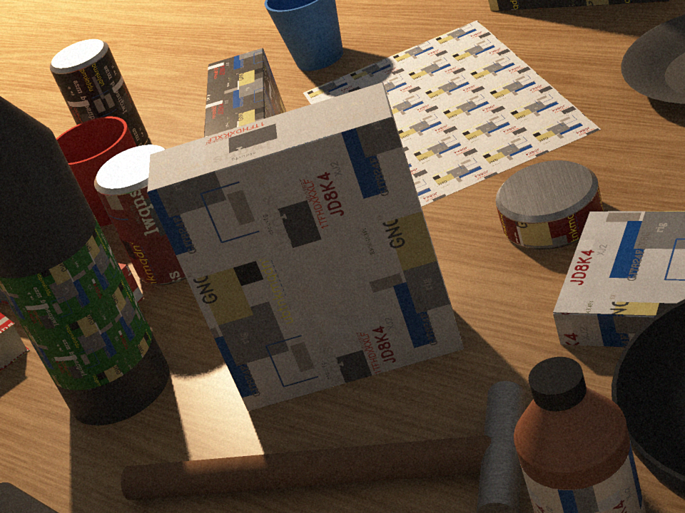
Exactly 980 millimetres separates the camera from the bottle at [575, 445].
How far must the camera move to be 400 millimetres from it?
580 millimetres

